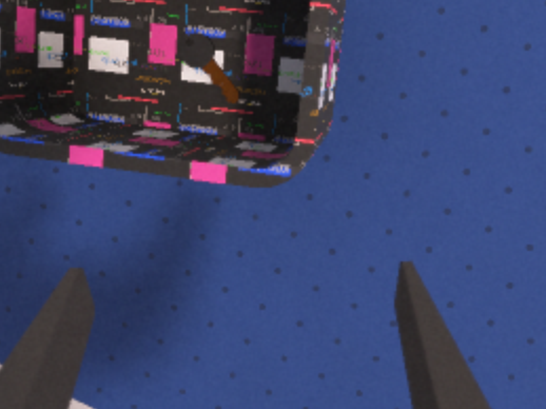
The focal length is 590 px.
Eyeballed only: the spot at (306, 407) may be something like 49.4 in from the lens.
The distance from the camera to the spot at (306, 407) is 13.8 in.
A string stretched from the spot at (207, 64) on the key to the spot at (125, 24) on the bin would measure 2 in.
